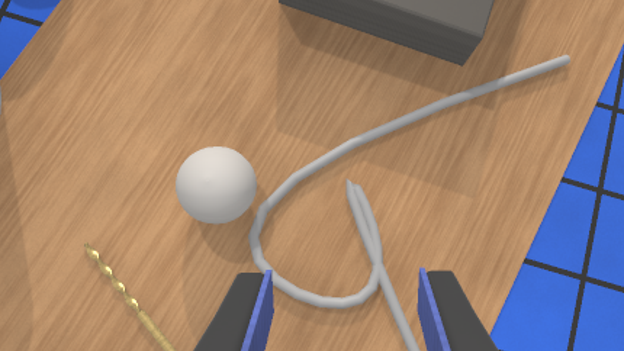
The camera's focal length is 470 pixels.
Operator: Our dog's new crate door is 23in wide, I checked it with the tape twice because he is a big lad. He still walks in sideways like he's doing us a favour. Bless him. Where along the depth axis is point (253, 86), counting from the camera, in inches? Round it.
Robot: about 8in
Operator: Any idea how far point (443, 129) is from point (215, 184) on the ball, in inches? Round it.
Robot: about 4in
